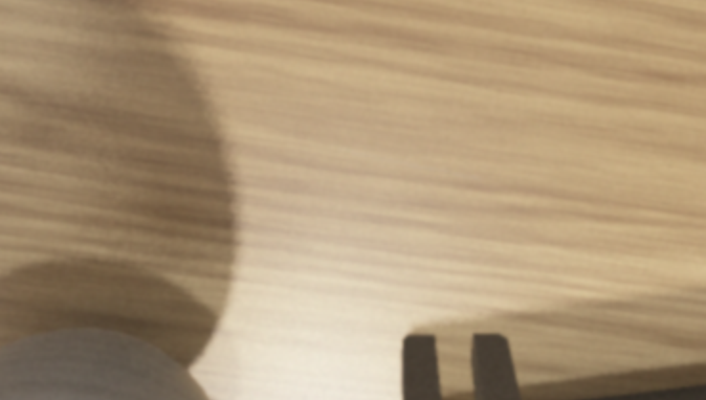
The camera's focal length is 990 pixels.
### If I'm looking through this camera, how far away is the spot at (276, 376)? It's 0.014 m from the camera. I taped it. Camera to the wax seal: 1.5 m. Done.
Roughly 0.206 m. The 0.014 m figure must have the wrong number or unit.

